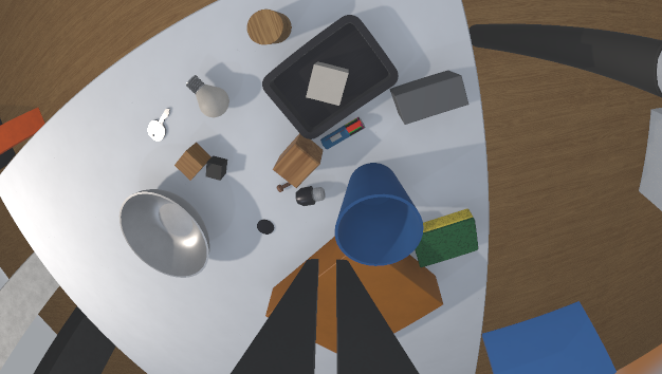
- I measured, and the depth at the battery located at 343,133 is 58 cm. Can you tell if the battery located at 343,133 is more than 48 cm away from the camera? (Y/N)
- Y.
